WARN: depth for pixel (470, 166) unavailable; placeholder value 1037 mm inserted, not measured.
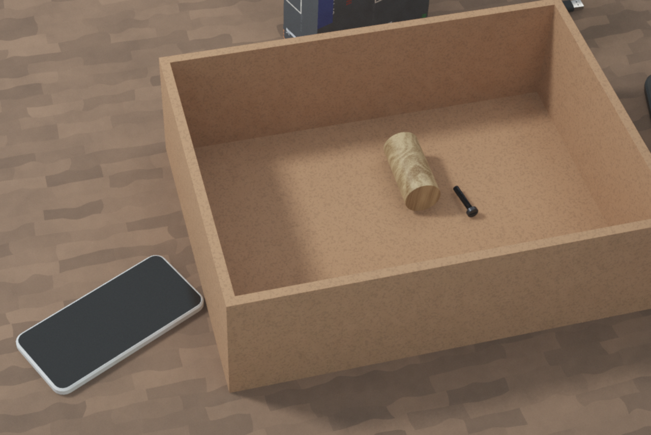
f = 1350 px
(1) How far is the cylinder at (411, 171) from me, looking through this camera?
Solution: around 1284 mm
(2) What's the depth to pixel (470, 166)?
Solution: around 1339 mm
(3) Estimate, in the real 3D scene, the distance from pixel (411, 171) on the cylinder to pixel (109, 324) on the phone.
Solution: around 320 mm
